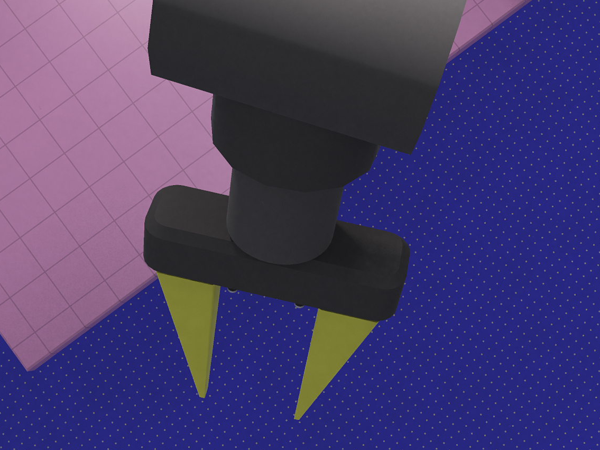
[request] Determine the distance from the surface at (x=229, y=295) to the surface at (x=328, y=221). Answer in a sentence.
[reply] It's about 116.1 cm.
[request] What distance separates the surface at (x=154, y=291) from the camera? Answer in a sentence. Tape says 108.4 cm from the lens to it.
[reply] The camera is 108.4 cm from the surface at (x=154, y=291).
